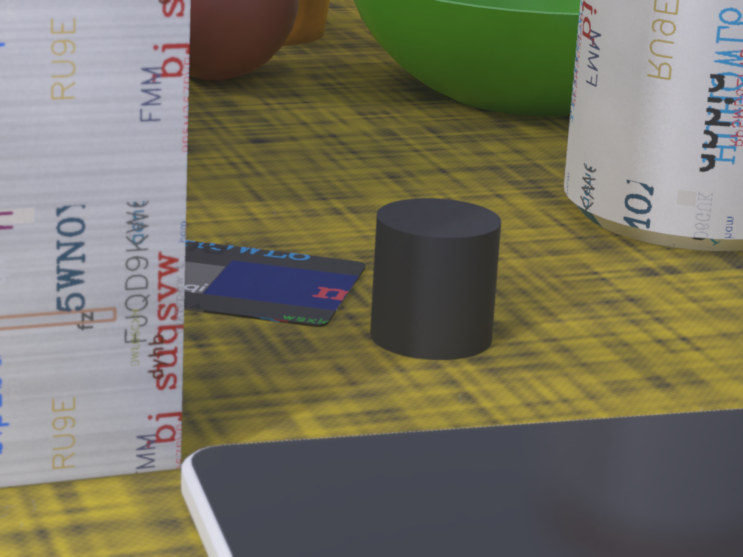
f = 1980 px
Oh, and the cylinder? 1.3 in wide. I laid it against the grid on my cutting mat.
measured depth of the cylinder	20.6 in
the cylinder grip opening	1.3 in
